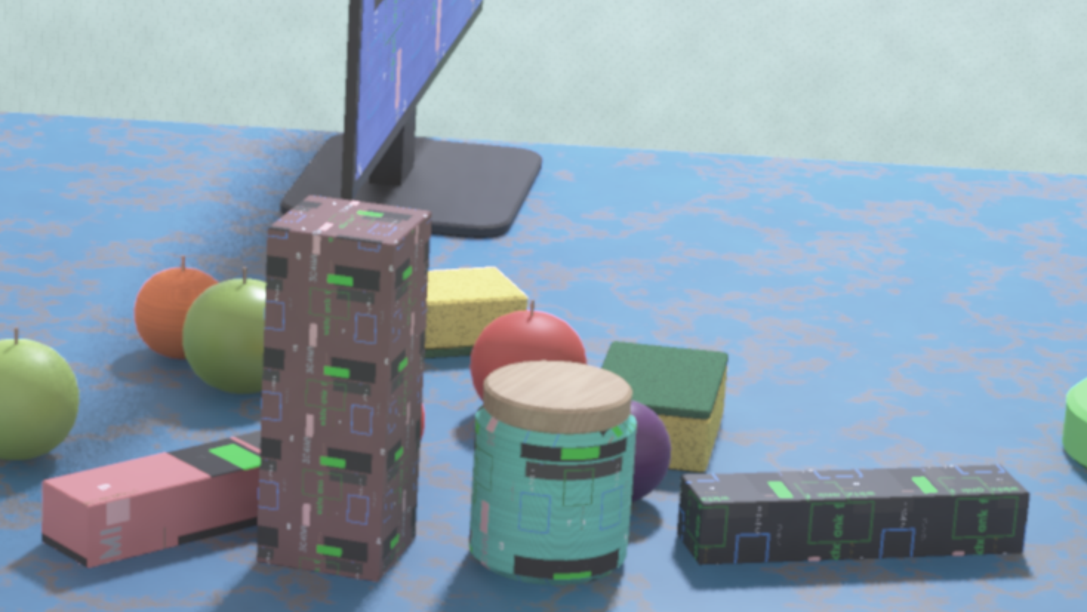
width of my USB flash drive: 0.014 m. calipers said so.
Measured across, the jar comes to 0.09 m.
